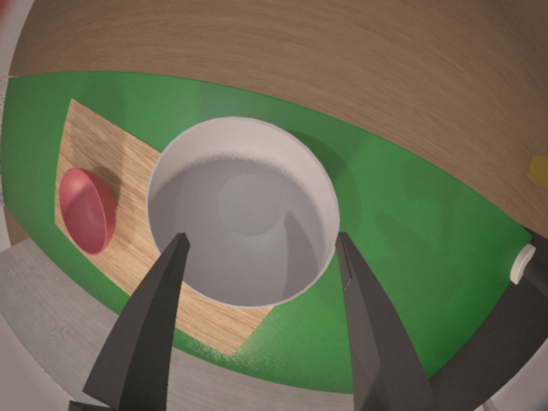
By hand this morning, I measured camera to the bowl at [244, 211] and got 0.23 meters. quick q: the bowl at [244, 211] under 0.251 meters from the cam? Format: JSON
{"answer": true}
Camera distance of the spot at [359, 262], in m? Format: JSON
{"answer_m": 0.093}
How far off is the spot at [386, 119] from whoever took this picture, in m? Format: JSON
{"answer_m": 0.828}
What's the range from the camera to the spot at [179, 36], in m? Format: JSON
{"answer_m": 0.813}
